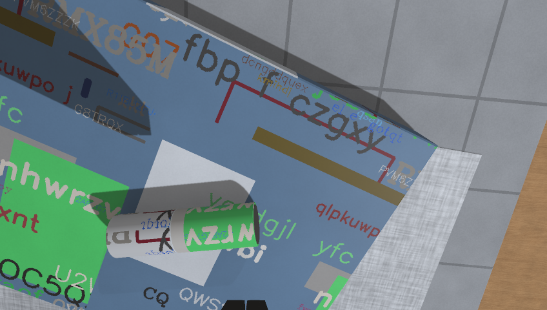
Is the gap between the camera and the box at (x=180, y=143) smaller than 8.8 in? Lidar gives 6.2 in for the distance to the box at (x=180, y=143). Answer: Yes.
